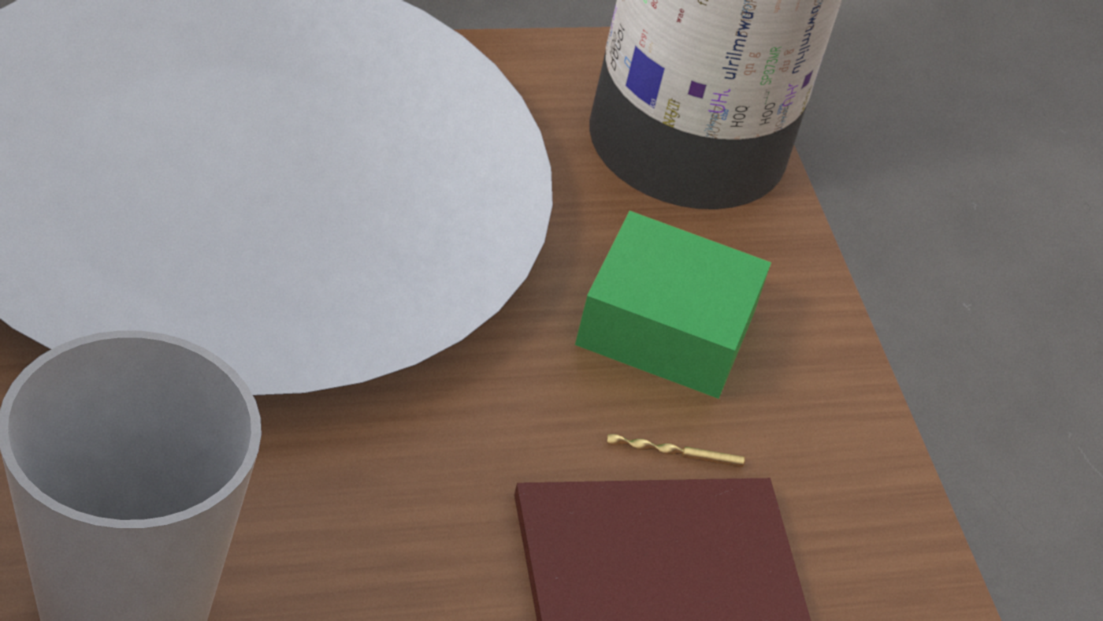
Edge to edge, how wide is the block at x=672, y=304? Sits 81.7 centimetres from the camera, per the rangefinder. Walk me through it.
Distance = 81.7 cm (from the question)
Edges: (597, 275), (746, 331)
Size in the image = √((746 − 597)² + (331 − 275)²) = 159 px
Focal length ≈ 2140 px
Actual size = distance × size in the image / focal length = 81.7 × 159 / 2140 = 6.1 cm
